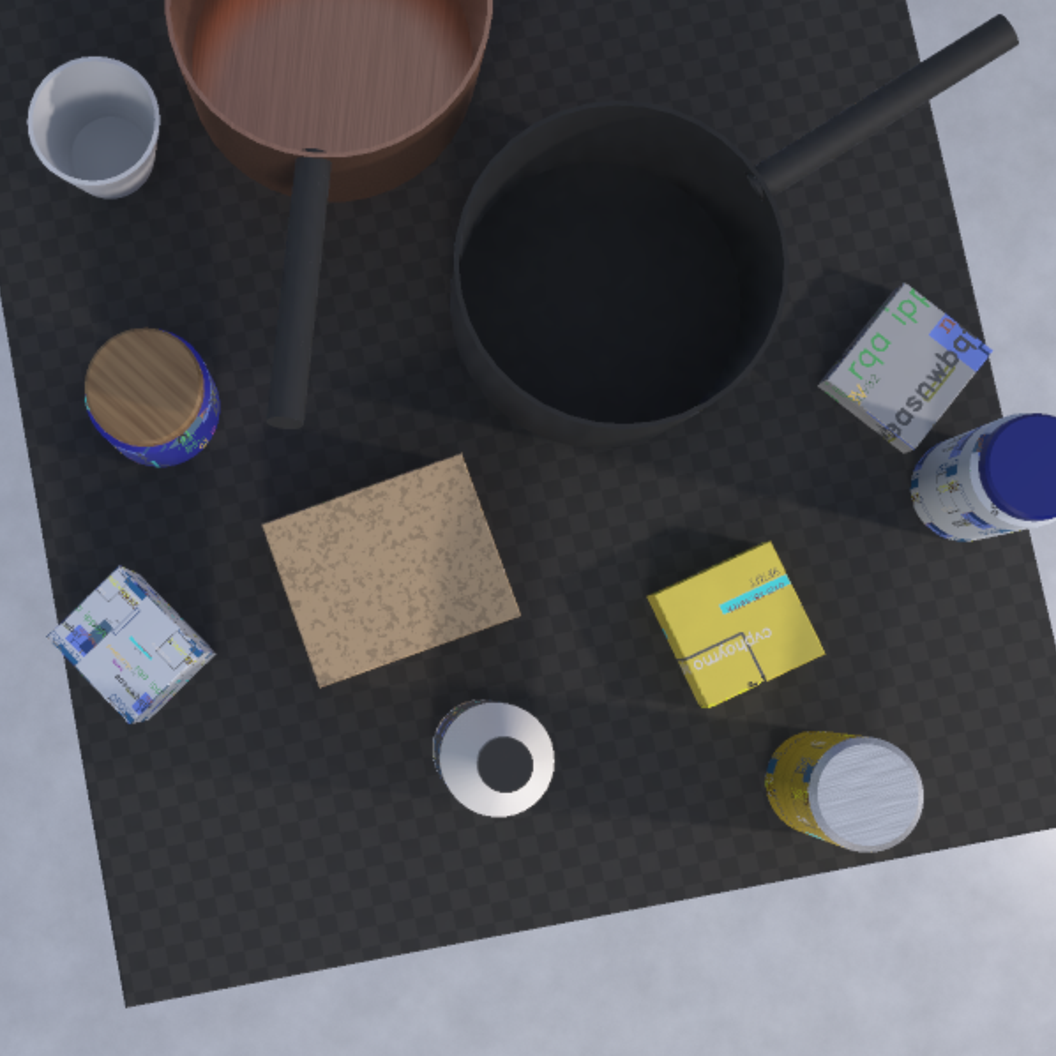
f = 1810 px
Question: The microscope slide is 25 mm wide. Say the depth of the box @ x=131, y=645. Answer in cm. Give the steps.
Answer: Real size ~ 7.7 cm
Edges: (85, 598), (175, 691)
Apparent size = sqrt((175 - 85)**2 + (691 - 598)**2) = 129 px
Depth = focal length * real size / apparent size = 1810 * 7.7 / 129 = 108.0 cm
